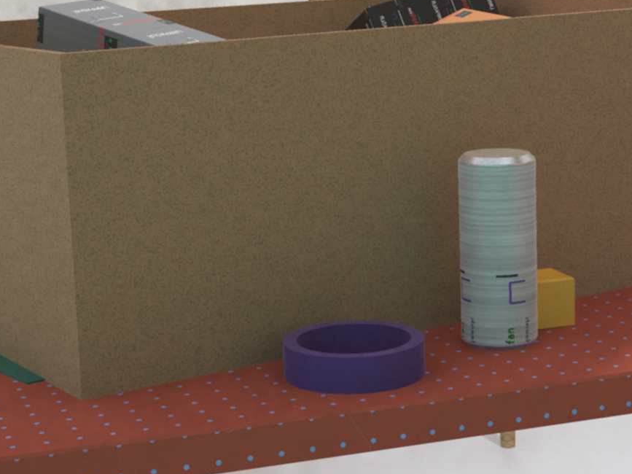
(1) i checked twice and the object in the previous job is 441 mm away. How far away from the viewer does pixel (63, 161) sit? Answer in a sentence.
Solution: The z-distance from the camera to pixel (63, 161) is 988 mm.
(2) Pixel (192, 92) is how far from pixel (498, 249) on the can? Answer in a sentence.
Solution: The Euclidean distance from pixel (498, 249) on the can to pixel (192, 92) measures 233 mm.
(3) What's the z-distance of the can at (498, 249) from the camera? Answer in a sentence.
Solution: The camera is separated from the can at (498, 249) by 1074 mm.
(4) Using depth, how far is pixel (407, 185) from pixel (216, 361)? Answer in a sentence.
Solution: As the crow flies, pixel (407, 185) to pixel (216, 361) is 189 mm.
